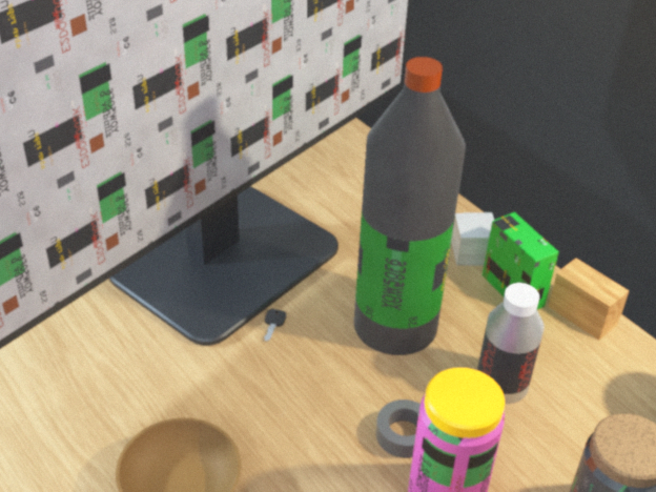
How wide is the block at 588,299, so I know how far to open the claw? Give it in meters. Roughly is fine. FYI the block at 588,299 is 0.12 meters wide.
0.12 meters
